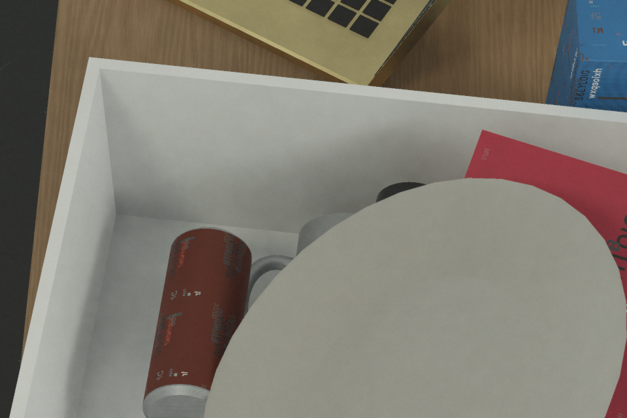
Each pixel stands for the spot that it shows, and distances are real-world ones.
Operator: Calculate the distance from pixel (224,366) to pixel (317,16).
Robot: roughly 370 mm
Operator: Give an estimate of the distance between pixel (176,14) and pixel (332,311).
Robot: Somewhere around 375 mm.
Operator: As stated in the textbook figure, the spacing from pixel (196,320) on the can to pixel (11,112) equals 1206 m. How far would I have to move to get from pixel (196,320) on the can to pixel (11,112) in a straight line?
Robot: It looks closer to 1206 mm, so I'd double-check that 1206 m.
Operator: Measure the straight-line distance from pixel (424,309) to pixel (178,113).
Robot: They're about 222 mm apart.
